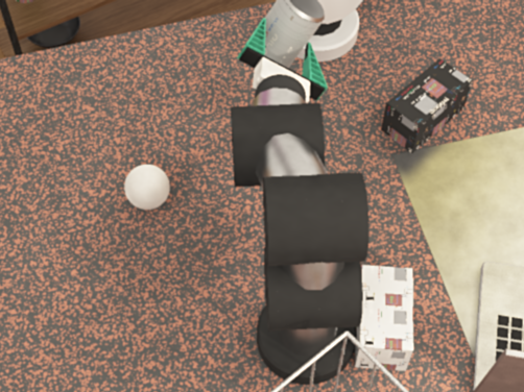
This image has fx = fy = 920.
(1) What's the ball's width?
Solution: It's about 7 cm across.
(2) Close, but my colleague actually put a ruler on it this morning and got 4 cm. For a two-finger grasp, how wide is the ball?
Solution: Using the given value, 4 cm.
